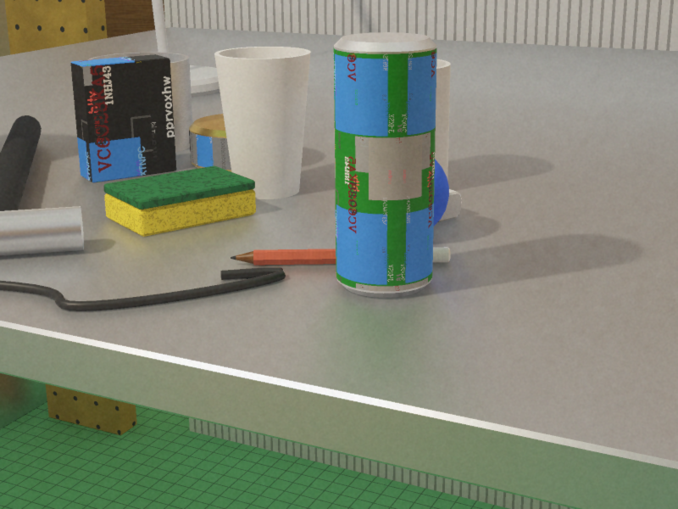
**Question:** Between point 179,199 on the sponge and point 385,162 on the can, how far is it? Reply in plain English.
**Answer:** Measured point to point, point 385,162 on the can and point 179,199 on the sponge are 19 cm apart.

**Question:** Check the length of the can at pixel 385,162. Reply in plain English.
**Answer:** The longest visible dimension of the can at pixel 385,162 is 13.7 cm.

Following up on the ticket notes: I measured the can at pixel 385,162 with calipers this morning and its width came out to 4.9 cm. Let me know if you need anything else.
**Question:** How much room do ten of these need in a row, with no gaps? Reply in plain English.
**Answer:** That comes to 49 cm.

